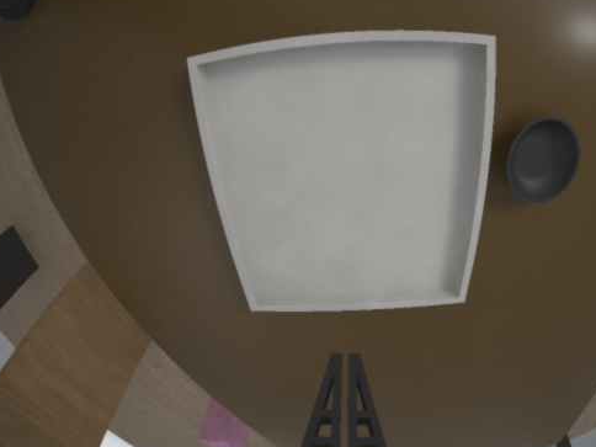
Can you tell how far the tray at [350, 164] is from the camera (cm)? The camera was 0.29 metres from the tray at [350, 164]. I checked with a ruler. 29 cm
